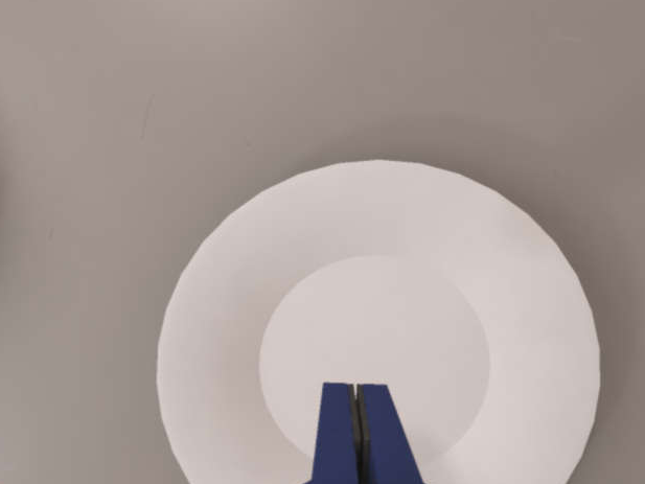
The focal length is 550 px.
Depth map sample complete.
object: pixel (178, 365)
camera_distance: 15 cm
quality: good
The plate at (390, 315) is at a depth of 15.6 cm.
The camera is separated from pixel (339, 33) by 14.8 cm.
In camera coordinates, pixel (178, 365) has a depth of 15 cm.
